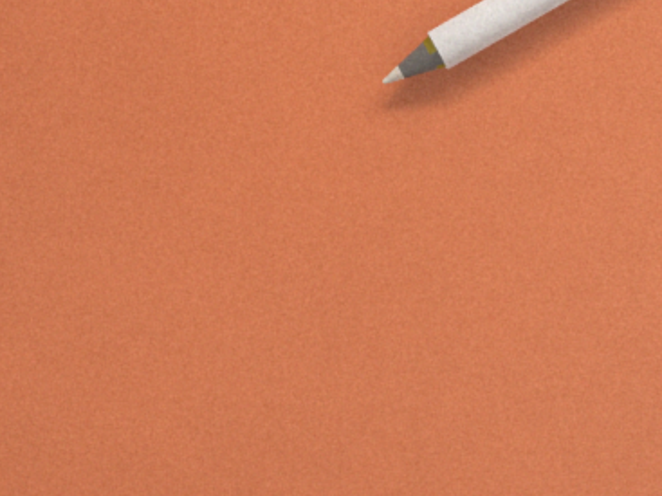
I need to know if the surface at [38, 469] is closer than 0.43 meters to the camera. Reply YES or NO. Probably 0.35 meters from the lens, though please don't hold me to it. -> YES
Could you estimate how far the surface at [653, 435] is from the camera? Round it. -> 0.3 meters
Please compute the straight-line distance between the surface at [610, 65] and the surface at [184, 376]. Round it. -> 0.15 meters
